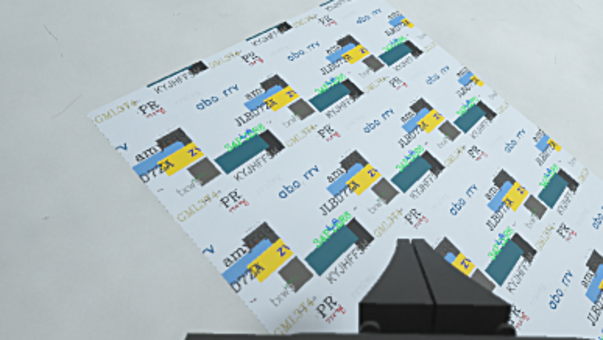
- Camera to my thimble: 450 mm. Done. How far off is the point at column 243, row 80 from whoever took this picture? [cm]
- 24.2 cm
